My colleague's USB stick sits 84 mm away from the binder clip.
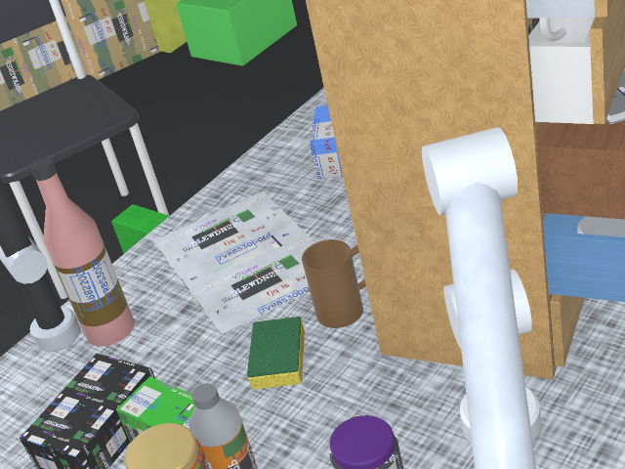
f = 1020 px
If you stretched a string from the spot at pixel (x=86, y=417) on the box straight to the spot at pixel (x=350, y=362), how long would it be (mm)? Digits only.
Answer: 355
